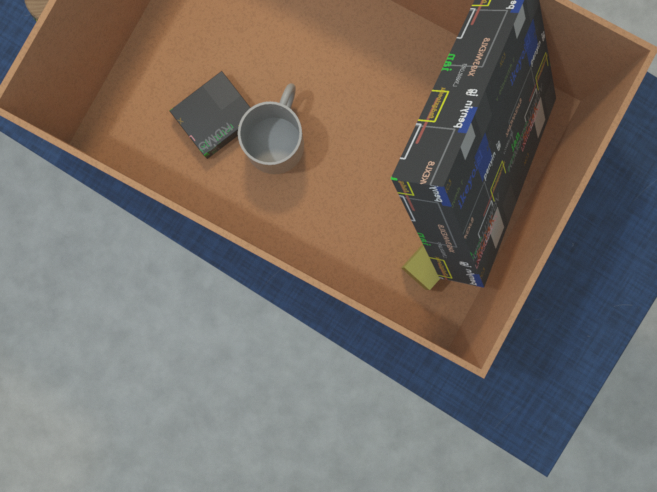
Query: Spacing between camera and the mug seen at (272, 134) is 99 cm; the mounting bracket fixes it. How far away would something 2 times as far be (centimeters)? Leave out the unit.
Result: 198
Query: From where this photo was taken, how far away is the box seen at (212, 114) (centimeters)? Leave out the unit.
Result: 96.7
